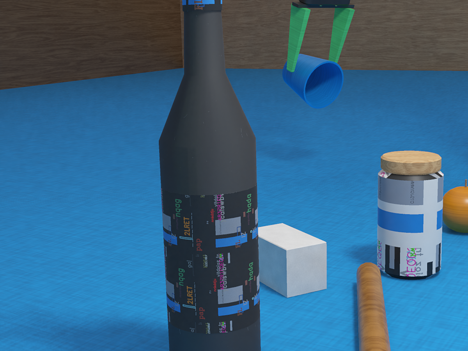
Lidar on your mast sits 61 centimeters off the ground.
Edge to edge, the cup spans 9.7 centimeters.
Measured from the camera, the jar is 77.2 centimeters away.
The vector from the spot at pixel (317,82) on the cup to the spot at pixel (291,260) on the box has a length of 66.1 centimeters.
